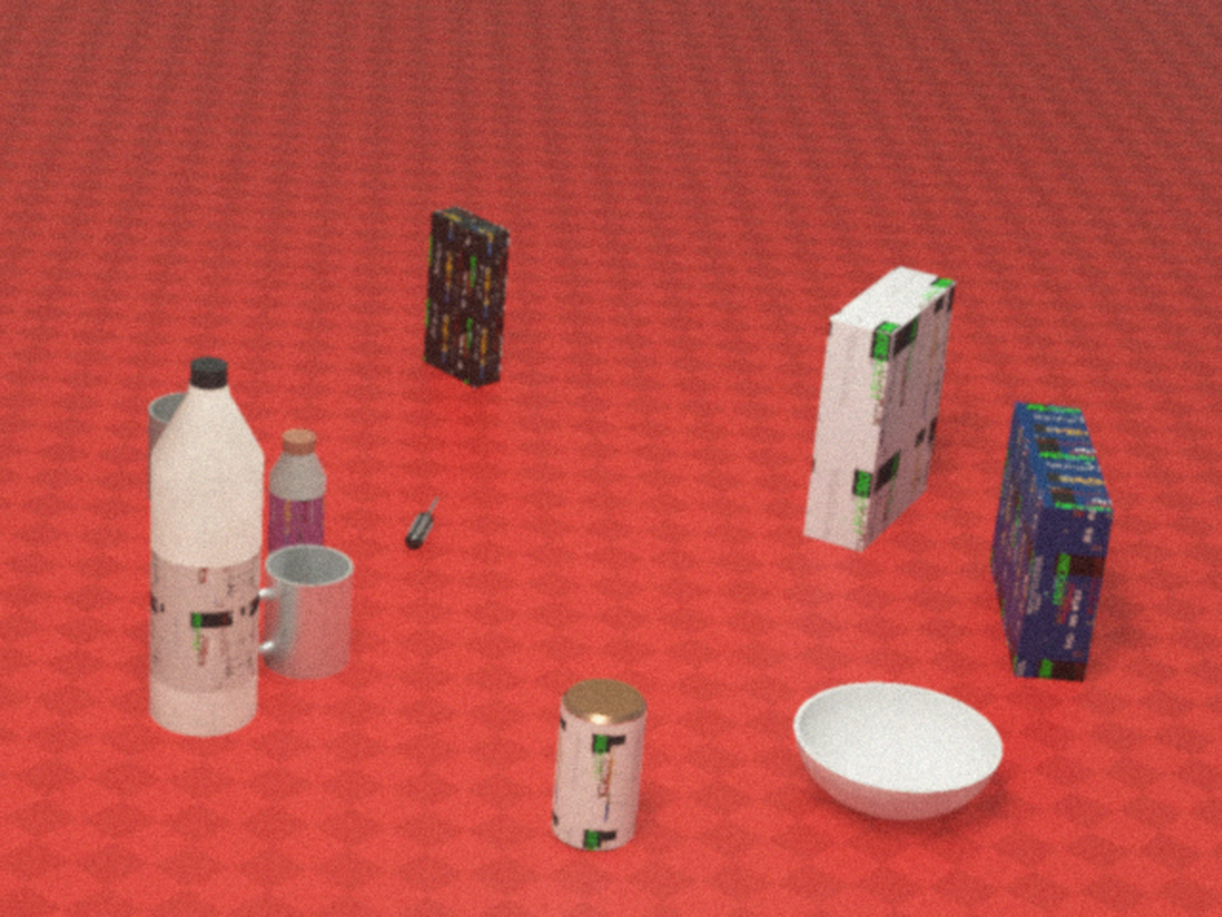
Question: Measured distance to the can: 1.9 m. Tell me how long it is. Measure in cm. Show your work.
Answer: Depth ≈ 190.0 cm (from the question)
Edge pixels: (592, 851), (606, 678)
Apparent span = √((606 - 592)² + (851 - 678)²) = 174 px
Focal length ≈ 2680 px
Physical span = depth · apparent span / focal length = 190.0 · 174 / 2680 = 12.3 cm
